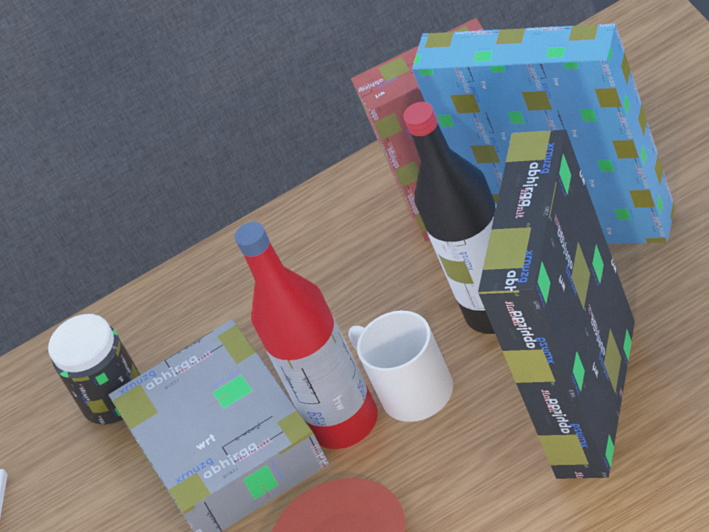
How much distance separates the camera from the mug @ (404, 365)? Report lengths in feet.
Roughly 8.8 ft

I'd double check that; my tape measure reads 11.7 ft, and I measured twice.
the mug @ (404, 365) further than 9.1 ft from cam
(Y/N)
Y

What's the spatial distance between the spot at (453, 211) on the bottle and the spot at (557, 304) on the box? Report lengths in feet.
Roughly 0.9 ft

